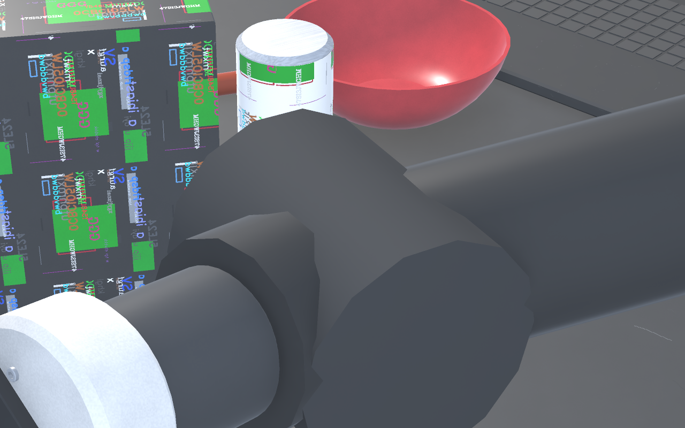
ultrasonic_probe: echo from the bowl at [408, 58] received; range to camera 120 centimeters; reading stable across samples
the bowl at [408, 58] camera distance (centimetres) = 120
